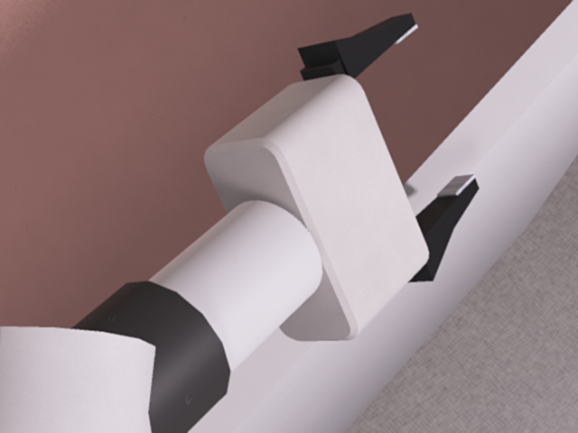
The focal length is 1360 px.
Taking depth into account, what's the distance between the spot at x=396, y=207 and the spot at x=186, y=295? 122 millimeters
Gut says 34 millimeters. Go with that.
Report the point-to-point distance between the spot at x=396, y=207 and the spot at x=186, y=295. 122 millimeters
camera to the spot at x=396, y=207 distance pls 575 millimeters
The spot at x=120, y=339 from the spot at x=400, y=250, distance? 168 millimeters
